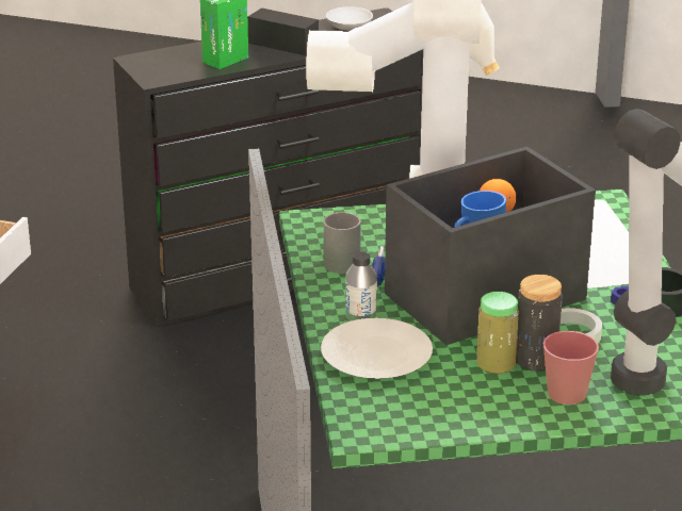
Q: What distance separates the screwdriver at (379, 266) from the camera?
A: Around 10.1 ft.
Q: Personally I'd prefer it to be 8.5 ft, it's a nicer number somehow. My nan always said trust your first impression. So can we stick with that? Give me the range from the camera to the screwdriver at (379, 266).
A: It's about 10.1 ft away.
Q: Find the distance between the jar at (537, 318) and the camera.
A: The depth is 9.1 ft.
